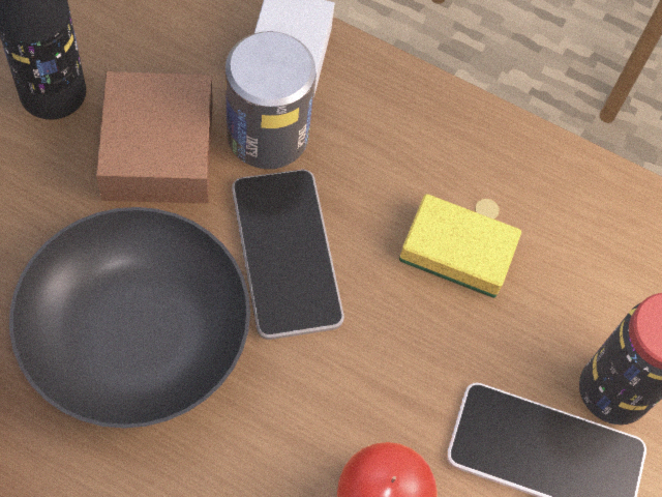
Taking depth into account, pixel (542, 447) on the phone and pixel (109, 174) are 41.9 cm apart.
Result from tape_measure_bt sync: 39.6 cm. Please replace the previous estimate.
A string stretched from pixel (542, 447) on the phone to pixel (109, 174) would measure 39.6 cm.
